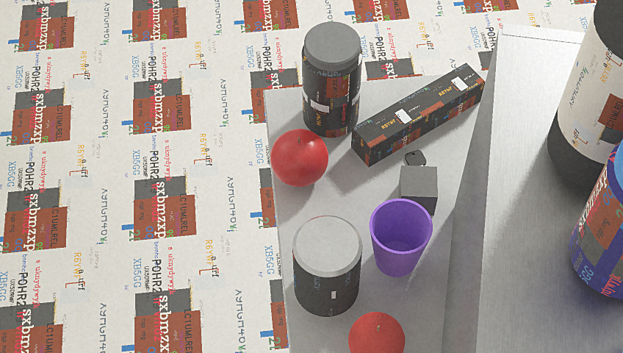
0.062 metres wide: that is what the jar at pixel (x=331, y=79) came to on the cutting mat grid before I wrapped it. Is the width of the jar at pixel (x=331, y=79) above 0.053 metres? yes
